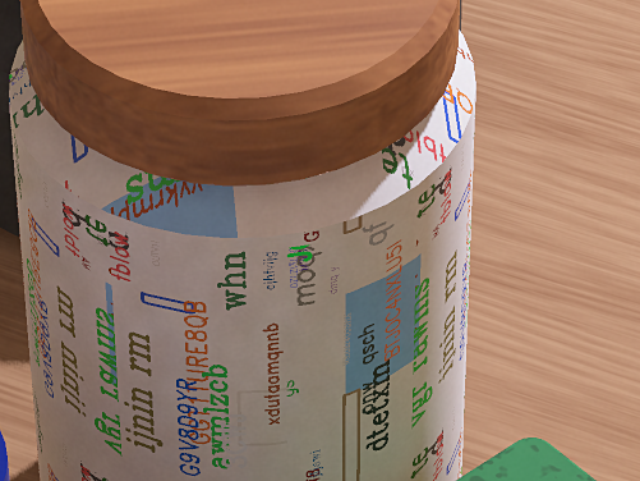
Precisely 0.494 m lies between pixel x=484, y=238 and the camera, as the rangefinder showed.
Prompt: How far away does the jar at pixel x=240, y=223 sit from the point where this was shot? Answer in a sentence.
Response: Seen from the camera, the jar at pixel x=240, y=223 lies at a depth of 0.385 m.

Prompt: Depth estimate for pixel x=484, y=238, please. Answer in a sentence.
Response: Pixel x=484, y=238 is at a depth of 0.494 m.

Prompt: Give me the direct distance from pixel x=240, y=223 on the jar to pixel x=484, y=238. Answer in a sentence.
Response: Measured point to point, pixel x=240, y=223 on the jar and pixel x=484, y=238 are 0.113 m apart.

